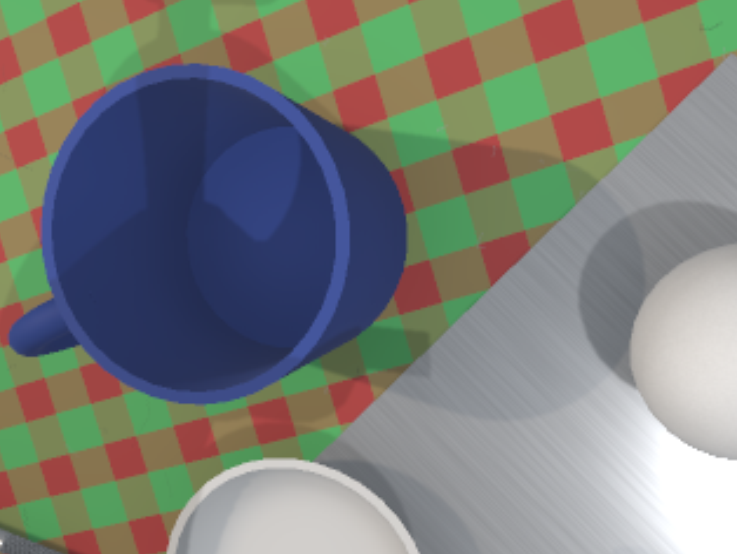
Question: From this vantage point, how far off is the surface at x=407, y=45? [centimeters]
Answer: 23.2

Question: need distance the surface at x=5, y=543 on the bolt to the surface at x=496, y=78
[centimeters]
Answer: 23.6

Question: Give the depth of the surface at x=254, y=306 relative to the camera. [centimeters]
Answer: 24.2

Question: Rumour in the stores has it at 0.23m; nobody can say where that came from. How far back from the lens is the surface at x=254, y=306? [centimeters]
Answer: 24.2

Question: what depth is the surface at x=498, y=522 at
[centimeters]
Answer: 23.2

